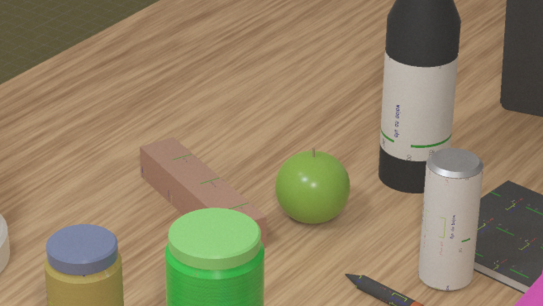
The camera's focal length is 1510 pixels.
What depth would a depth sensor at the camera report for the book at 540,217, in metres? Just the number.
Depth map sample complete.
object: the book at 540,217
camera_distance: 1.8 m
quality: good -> 1.8
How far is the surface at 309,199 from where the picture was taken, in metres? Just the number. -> 1.76
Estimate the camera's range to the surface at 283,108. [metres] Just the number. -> 2.06
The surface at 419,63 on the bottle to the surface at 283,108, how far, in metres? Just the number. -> 0.32
